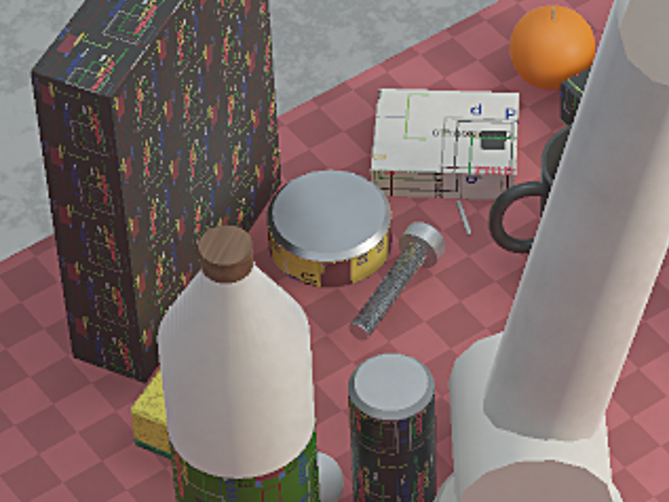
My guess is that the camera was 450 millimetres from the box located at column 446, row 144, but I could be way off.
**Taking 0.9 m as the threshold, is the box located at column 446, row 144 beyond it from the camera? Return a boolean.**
true

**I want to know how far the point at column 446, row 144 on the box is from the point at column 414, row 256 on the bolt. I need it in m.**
0.1

